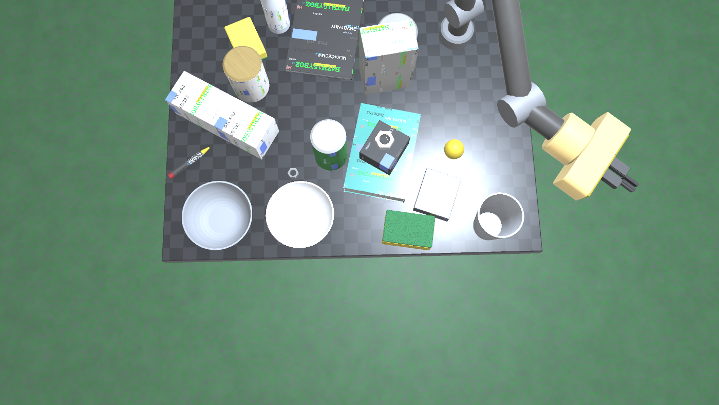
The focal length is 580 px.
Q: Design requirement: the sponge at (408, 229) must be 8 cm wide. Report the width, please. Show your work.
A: Depth ≈ 110.7 cm
Edges: (406, 246), (411, 212)
Apparent size = √((411 - 406)² + (246 - 212)²) = 34 px
True size = depth · apparent size / focal length = 110.7 · 34 / 580 = 6.5 cm
